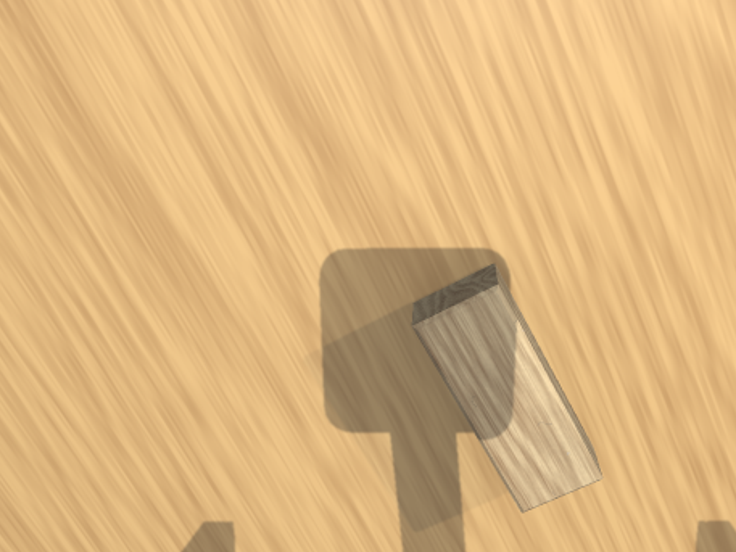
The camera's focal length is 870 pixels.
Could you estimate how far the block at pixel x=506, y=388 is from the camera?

182 mm

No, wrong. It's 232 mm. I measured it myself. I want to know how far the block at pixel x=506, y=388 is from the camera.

232 mm

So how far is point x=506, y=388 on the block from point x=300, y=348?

62 mm

